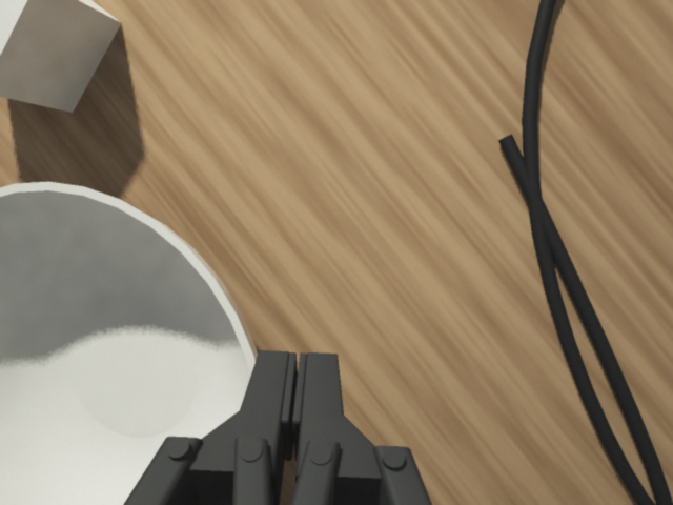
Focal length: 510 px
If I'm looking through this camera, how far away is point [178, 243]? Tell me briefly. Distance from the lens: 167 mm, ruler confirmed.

The z-distance from the camera to point [178, 243] is 167 mm.

